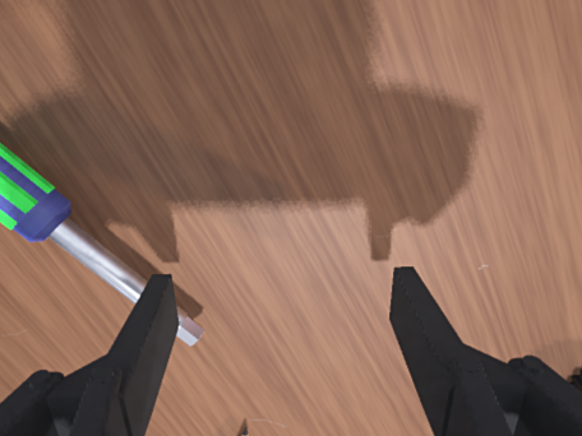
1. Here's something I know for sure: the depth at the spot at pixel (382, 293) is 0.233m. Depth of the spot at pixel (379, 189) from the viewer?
0.206m.
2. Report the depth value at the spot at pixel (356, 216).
0.212m.
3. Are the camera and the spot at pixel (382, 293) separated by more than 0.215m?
Yes.
